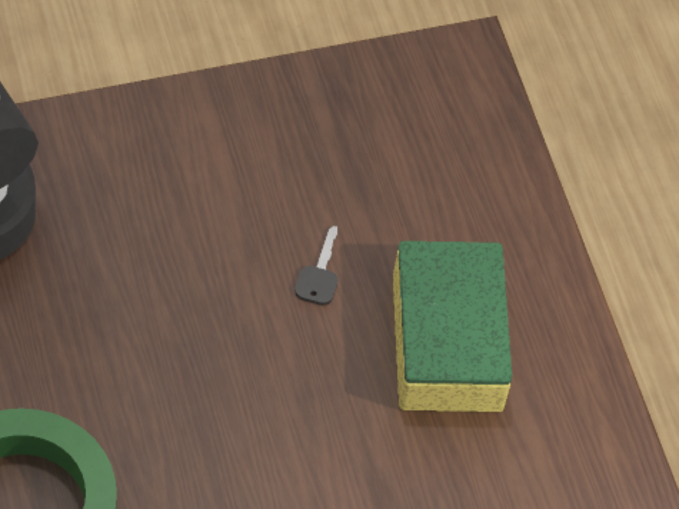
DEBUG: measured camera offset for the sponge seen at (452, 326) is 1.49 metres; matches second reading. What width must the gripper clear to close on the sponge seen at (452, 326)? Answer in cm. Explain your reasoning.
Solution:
Depth ≈ 149.0 cm (from the question)
Edge pixels: (396, 328), (508, 323)
Size in the image = √((508 - 396)² + (328 - 323)²) = 112 px
Focal length ≈ 2730 px
True size = depth · size in the image / focal length = 149.0 · 112 / 2730 = 6.1 cm
